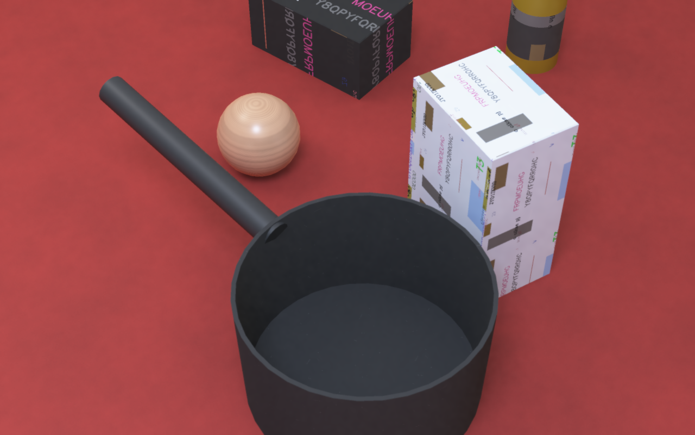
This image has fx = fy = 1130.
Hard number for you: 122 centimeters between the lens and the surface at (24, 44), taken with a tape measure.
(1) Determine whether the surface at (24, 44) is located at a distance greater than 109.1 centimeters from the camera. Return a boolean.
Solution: True
